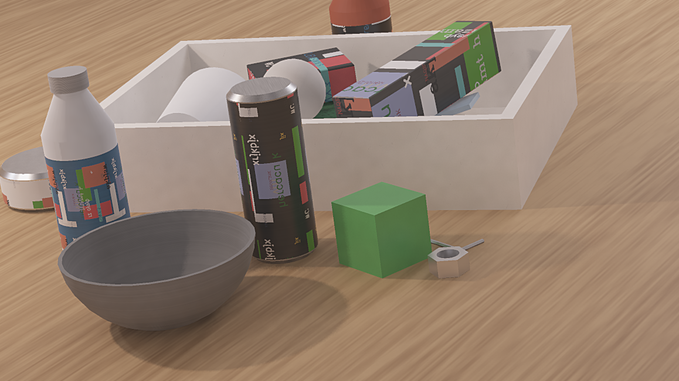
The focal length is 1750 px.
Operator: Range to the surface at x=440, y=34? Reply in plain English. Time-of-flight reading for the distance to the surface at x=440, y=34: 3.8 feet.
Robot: Measured from the camera, the surface at x=440, y=34 is 3.8 feet away.
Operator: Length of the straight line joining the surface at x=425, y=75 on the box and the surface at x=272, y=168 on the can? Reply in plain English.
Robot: A straight line from the surface at x=425, y=75 on the box to the surface at x=272, y=168 on the can would be 0.6 feet long.
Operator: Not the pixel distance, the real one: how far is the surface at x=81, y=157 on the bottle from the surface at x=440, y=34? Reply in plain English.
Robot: The vector from the surface at x=81, y=157 on the bottle to the surface at x=440, y=34 has a length of 0.9 feet.
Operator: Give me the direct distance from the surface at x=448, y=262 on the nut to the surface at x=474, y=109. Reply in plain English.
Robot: The vector from the surface at x=448, y=262 on the nut to the surface at x=474, y=109 has a length of 0.9 feet.
